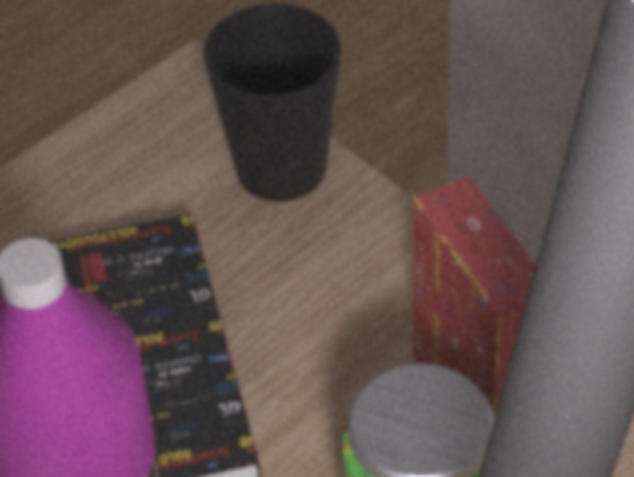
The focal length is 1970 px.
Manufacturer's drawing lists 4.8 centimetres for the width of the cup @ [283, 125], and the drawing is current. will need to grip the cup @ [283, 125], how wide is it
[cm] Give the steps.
Real size = 4.8 cm (as stated)
No estimate is needed, so the answer is 4.8 cm.
